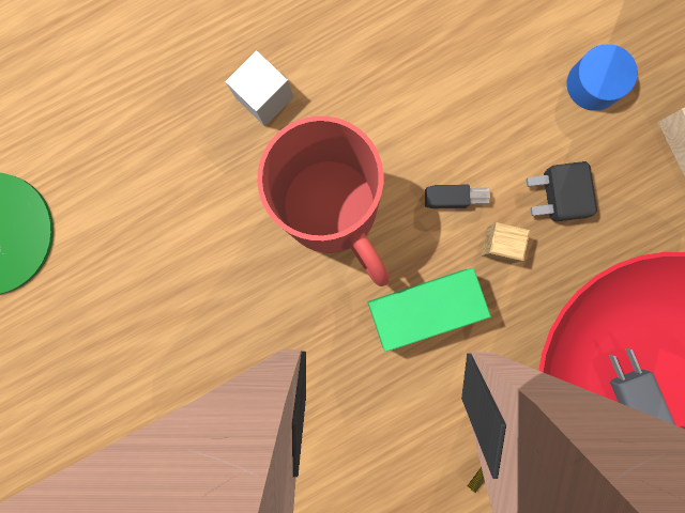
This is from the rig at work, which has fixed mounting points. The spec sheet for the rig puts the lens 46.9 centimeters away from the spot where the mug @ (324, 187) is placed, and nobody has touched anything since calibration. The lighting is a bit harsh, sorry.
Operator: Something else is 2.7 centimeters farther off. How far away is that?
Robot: 49.6 centimeters
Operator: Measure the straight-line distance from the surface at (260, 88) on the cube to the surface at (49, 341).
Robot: 31.6 centimeters
